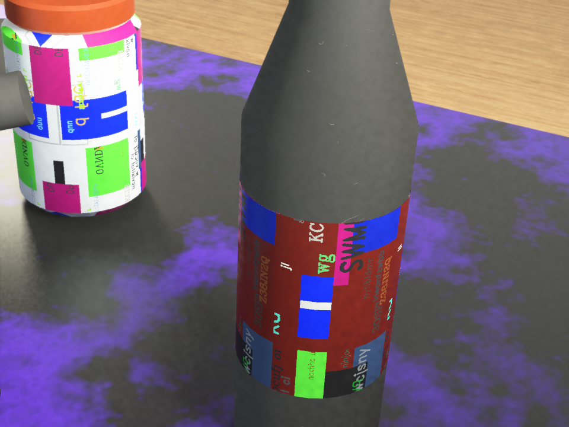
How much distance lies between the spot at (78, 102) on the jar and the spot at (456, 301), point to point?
21.6 cm
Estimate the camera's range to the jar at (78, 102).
46.8 cm
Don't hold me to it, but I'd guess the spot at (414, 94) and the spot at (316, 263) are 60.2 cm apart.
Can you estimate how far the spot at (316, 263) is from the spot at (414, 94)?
277.2 cm
